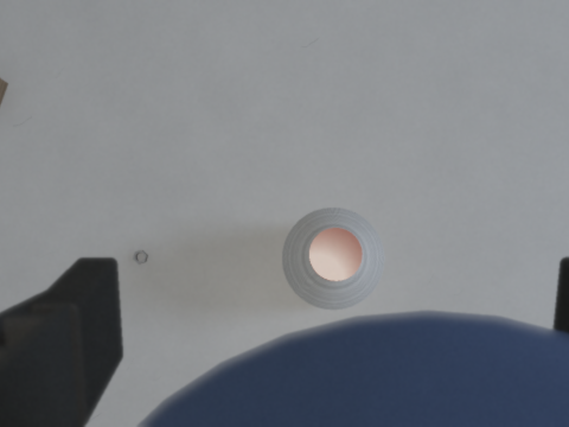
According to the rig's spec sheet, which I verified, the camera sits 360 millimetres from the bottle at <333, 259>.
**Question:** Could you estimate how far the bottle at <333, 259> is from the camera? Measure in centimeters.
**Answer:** 36 cm

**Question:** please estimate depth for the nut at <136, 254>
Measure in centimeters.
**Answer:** 49.7 cm

